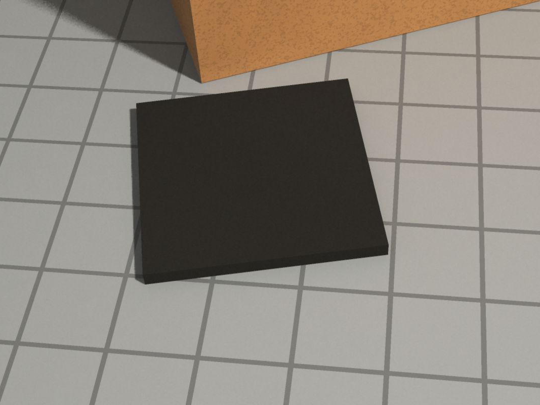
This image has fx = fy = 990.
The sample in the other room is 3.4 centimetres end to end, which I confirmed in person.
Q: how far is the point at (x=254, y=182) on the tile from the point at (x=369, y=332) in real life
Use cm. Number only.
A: 9.2
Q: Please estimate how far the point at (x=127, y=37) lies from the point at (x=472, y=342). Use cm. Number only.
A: 25.4
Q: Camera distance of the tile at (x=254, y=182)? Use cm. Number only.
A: 45.2
